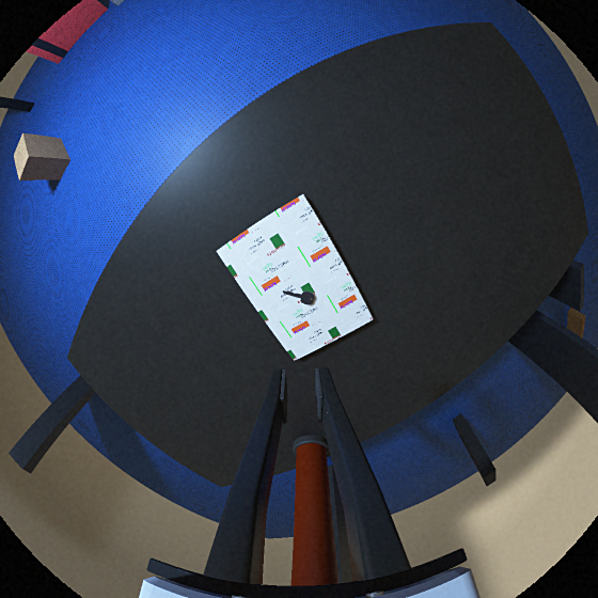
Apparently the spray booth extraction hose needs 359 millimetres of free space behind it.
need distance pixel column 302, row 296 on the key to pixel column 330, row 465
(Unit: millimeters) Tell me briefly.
Roughly 2134 millimetres in a straight line.

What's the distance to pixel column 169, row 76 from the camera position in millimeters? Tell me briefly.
Looks like 730 millimetres.

